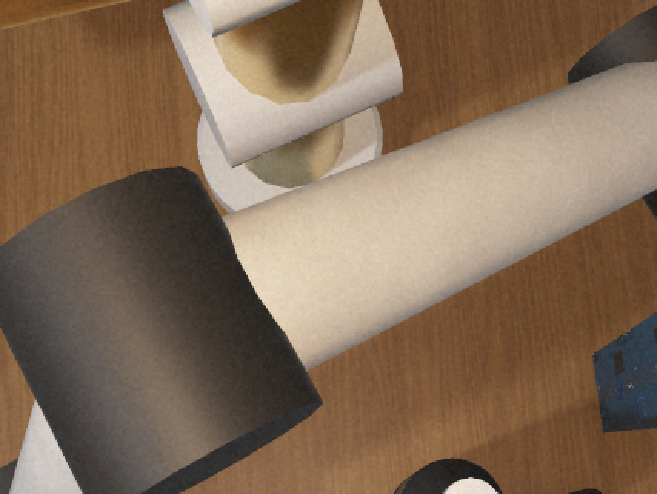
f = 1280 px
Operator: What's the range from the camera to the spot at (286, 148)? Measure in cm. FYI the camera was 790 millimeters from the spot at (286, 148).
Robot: 79 cm
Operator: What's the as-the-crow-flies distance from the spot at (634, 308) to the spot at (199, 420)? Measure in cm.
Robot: 60.2 cm
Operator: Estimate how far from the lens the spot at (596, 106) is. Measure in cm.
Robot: 52.7 cm
